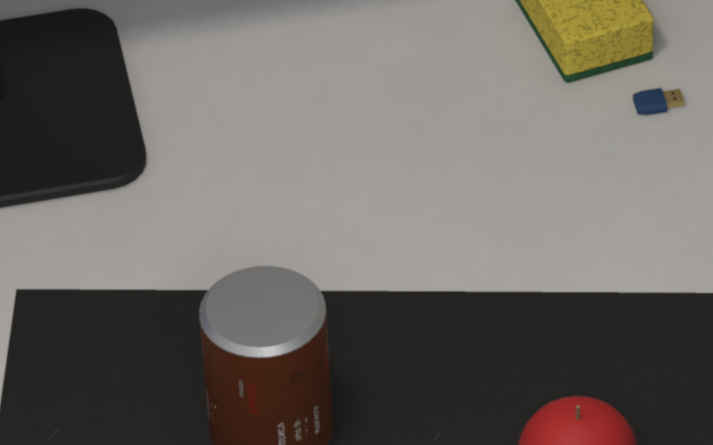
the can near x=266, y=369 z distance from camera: 2.37 m.
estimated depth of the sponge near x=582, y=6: 2.67 m.
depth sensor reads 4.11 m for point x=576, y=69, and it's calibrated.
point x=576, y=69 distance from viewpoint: 4.11 m.
